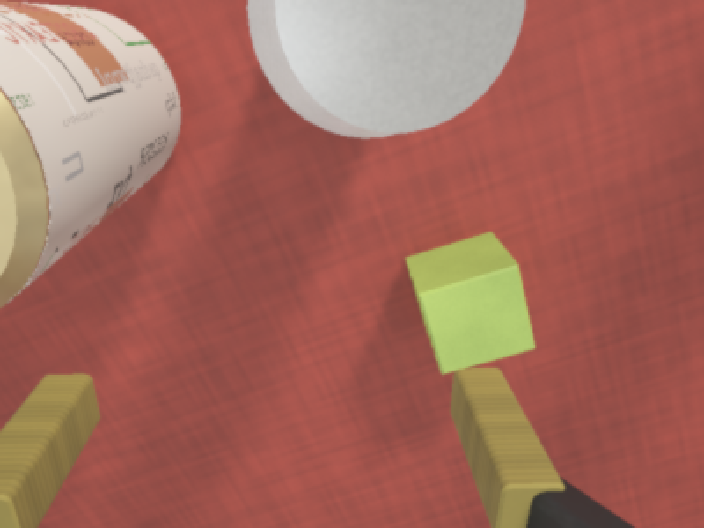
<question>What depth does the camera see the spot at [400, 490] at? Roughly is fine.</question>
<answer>12 in</answer>
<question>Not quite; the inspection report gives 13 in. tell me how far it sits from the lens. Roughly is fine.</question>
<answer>13 in</answer>
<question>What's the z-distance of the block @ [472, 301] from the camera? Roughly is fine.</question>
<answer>9 in</answer>
